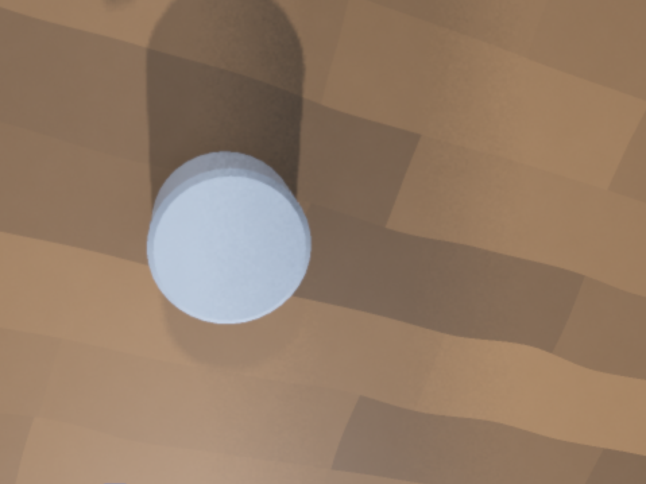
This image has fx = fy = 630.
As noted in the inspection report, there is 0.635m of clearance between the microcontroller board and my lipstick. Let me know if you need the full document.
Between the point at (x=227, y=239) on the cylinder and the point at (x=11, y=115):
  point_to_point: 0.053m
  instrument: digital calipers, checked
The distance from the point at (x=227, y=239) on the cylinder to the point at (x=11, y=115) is 0.053m.
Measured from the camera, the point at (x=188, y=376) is 0.154m away.
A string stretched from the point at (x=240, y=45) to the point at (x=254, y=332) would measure 0.067m.
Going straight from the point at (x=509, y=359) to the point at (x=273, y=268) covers 0.079m.
